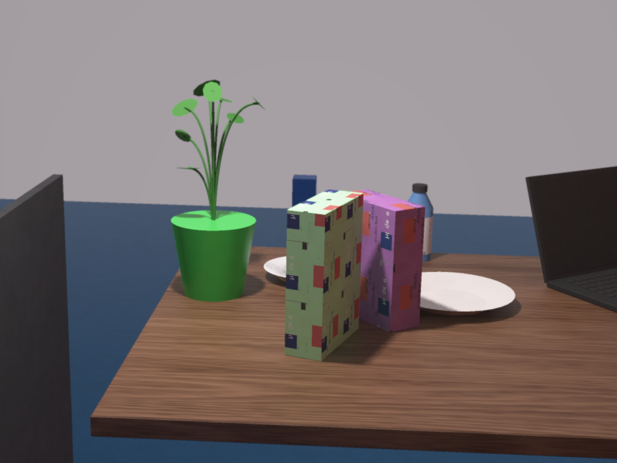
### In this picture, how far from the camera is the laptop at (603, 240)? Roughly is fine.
roughly 2 meters

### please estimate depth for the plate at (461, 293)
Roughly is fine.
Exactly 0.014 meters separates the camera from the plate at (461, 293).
I think there's been a mix-up: it looks like 1.8 meters, not 0.014 meters.

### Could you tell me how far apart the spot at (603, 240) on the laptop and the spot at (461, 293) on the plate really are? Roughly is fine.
roughly 0.3 meters

